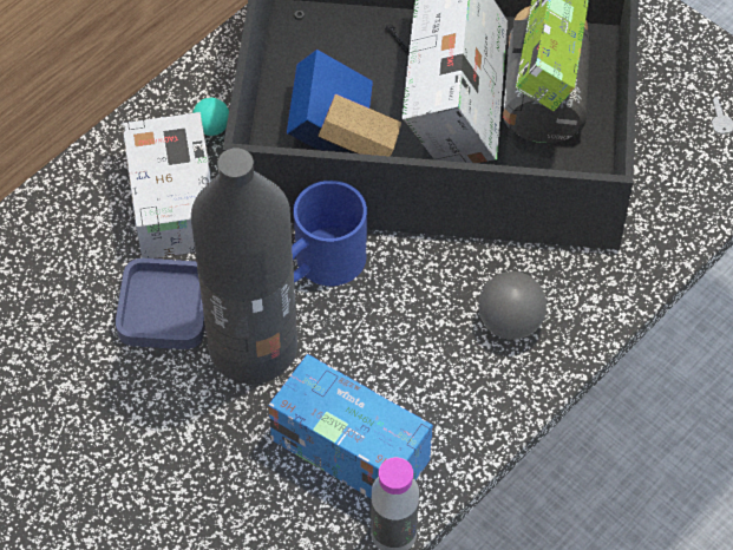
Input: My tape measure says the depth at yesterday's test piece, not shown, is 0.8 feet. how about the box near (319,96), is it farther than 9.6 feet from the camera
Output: No.
